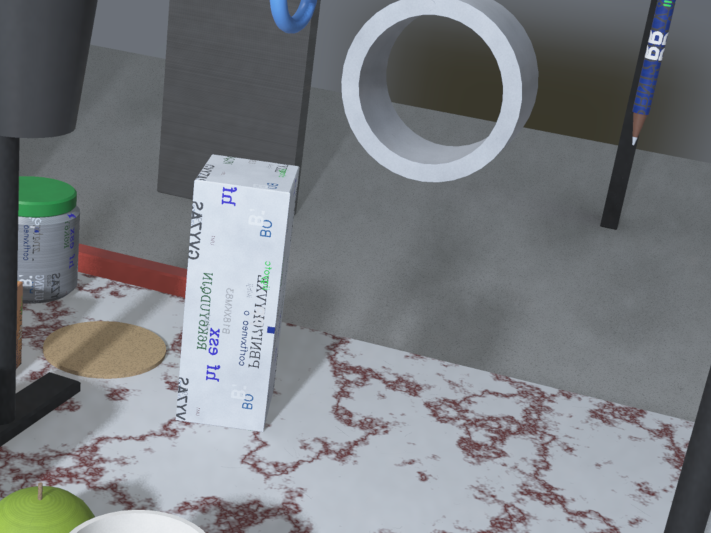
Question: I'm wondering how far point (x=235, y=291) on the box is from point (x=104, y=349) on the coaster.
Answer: 0.189 m

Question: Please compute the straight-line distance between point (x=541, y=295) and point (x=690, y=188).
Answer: 1.681 m

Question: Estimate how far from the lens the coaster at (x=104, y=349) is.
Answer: 0.902 m

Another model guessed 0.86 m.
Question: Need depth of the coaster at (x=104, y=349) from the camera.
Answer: 0.902 m

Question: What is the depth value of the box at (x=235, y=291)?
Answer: 0.774 m

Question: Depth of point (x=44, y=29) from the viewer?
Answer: 0.585 m

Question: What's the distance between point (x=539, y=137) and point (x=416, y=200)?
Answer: 1.402 m

